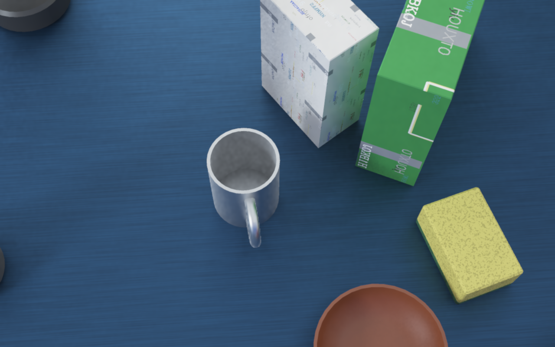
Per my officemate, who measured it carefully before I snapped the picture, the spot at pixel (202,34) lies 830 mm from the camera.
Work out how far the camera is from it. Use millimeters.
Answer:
830 mm
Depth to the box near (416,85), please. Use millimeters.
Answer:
roughly 597 mm
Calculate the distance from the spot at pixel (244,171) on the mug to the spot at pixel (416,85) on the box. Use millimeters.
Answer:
roughly 226 mm
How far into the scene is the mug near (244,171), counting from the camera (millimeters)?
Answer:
roughly 752 mm
